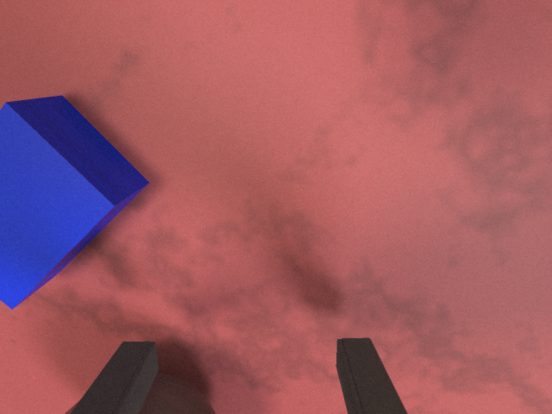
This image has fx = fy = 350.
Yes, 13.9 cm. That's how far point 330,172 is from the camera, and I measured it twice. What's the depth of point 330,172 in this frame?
13.9 cm
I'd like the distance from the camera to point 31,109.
12.5 cm
